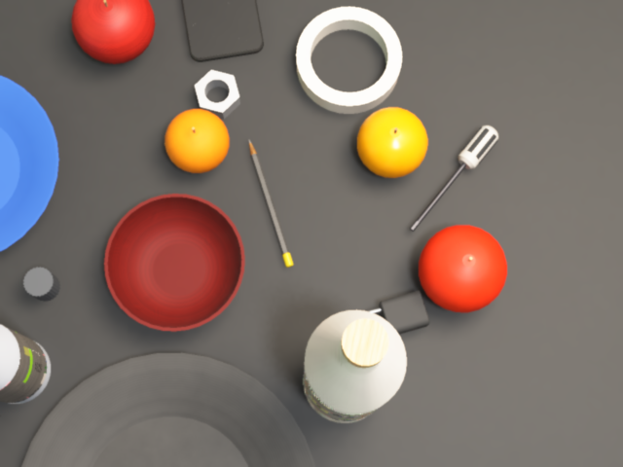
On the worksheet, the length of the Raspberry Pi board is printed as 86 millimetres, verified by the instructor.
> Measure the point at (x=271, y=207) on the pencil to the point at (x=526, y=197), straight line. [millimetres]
245 millimetres
